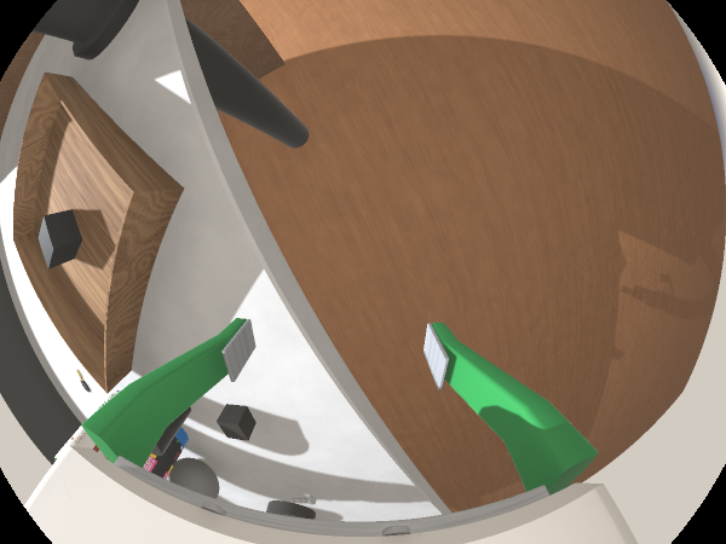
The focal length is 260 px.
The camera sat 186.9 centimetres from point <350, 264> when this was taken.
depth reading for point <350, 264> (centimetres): 186.9
